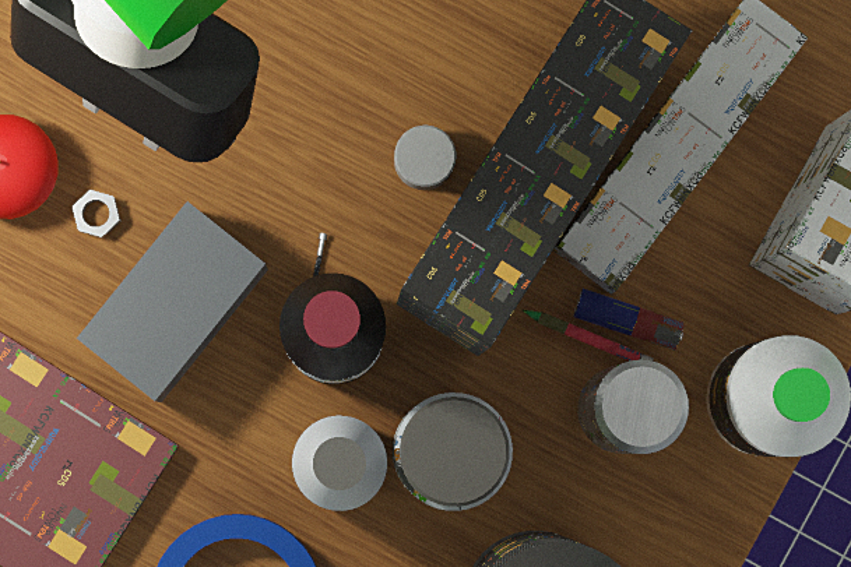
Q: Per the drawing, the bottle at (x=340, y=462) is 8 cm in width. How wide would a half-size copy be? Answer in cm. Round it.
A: 4
